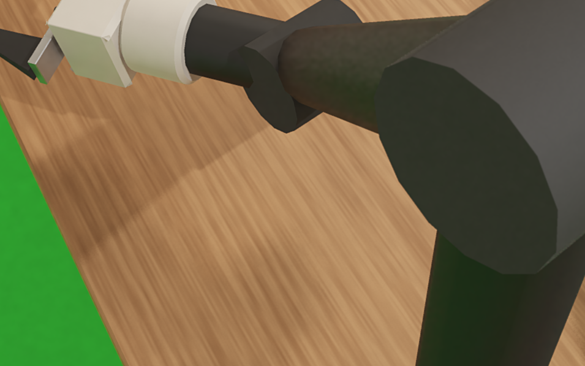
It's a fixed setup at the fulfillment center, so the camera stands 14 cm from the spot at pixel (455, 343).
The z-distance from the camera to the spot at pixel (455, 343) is 14 cm.
